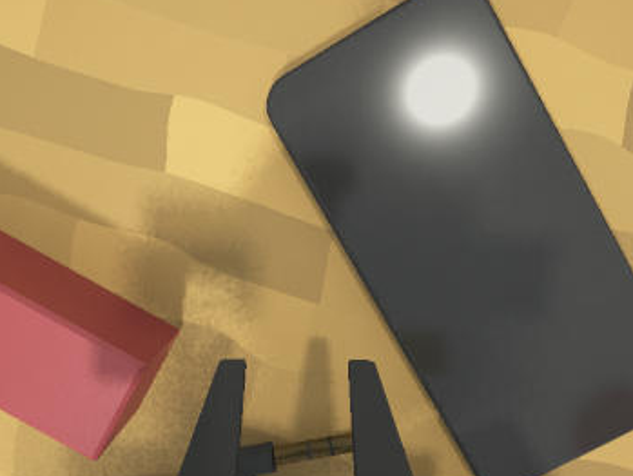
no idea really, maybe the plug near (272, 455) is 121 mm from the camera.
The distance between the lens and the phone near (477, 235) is 162 mm.
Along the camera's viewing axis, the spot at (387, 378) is 177 mm out.
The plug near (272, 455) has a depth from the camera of 173 mm.
